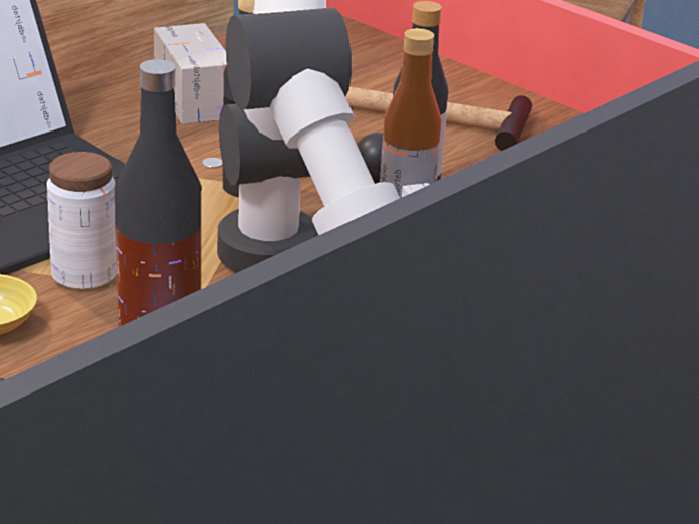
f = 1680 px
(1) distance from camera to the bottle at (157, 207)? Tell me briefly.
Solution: 1.45 m from the camera.
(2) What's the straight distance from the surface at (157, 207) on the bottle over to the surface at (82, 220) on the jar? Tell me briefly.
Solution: ~0.21 m
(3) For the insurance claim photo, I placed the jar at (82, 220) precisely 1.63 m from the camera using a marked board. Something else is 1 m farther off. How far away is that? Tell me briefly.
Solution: Going by the figure you gave, it's 2.63 m.
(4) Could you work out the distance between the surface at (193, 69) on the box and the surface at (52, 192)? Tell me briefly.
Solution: Straight line: 0.41 m.
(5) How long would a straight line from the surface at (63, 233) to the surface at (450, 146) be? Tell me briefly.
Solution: I get 0.55 m.
